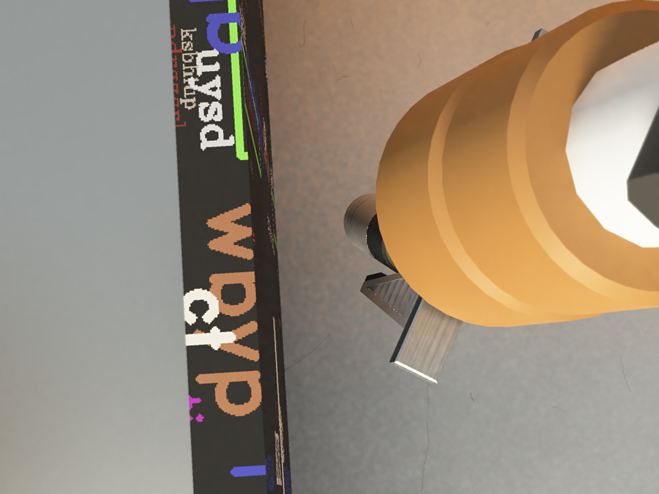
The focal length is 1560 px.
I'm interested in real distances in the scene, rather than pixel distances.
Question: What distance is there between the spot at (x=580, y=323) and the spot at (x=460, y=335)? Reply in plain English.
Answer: The Euclidean distance from the spot at (x=580, y=323) to the spot at (x=460, y=335) measures 0.054 m.

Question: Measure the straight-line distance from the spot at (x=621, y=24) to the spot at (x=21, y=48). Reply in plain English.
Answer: A string stretched from the spot at (x=621, y=24) to the spot at (x=21, y=48) would measure 1.358 m.

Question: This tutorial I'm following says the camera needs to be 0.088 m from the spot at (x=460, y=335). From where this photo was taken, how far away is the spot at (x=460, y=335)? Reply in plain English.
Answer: The spot at (x=460, y=335) sits 0.697 m from the camera.

